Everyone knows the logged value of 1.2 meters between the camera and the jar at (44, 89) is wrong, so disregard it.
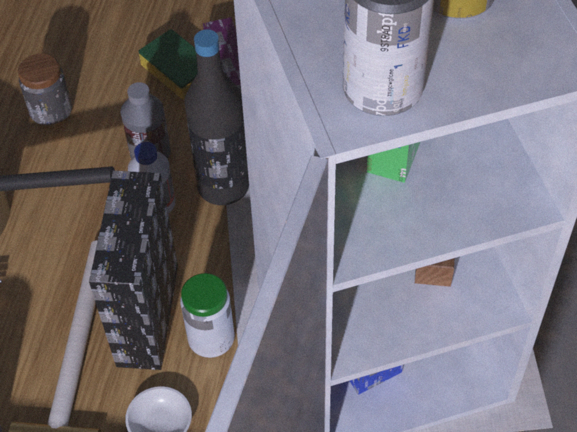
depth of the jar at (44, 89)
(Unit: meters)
1.62 m
